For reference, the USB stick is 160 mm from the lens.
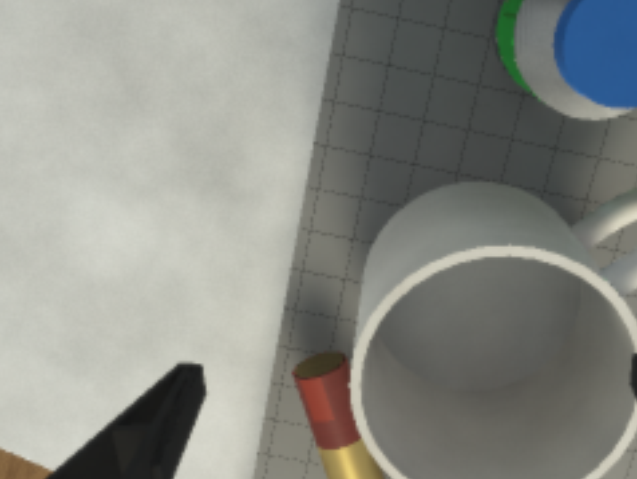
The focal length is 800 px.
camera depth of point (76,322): 318 mm
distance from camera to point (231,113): 289 mm
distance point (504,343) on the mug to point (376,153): 87 mm
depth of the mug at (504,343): 297 mm
